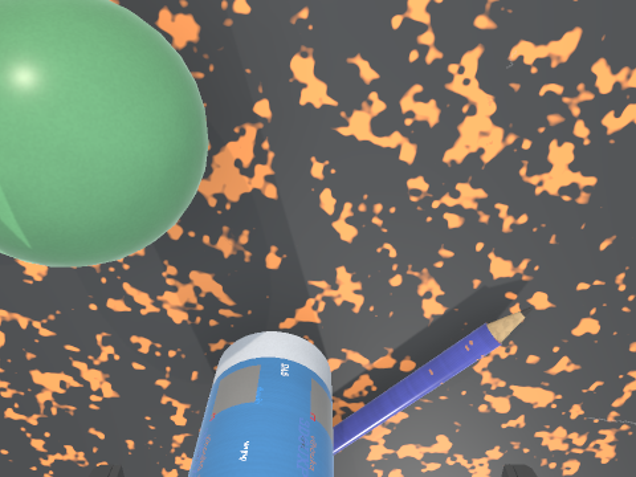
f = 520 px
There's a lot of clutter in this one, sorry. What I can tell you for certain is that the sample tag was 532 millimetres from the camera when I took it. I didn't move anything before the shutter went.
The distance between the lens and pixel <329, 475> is 158 millimetres.
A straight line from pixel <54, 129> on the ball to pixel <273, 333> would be 119 millimetres long.
